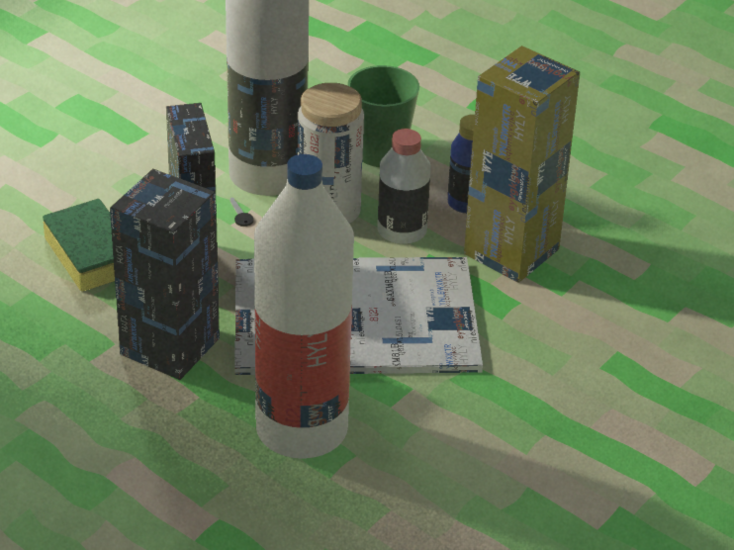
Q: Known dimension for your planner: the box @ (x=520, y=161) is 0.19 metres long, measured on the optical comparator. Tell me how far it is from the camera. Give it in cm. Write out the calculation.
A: True span ≈ 19.0 cm, as given
Edges: (505, 275), (532, 50)
Span in pixels = √((532 − 505)² + (275 − 50)²) = 227 px
Focal length ≈ 1850 px
Distance from the camera = focal length × true span ÷ span in pixels = 1850 × 19.0 ÷ 227 = 154.8 cm
